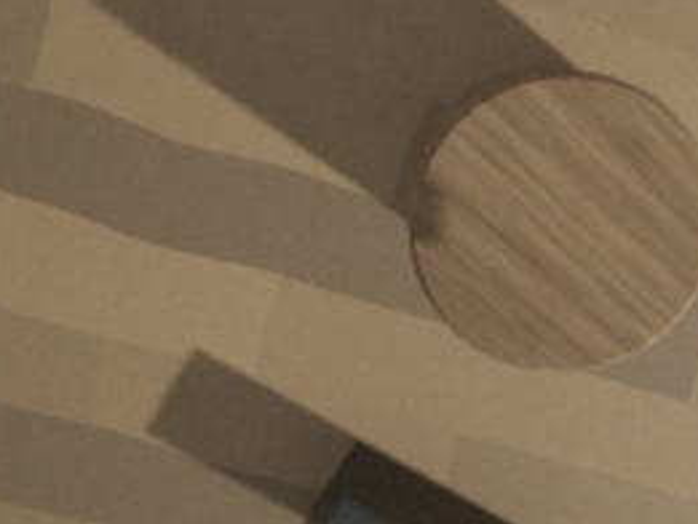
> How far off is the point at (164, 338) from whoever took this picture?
23.3 centimetres
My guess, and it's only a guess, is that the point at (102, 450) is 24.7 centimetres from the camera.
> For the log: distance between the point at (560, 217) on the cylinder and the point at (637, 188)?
1.6 centimetres
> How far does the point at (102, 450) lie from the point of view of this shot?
24.6 centimetres
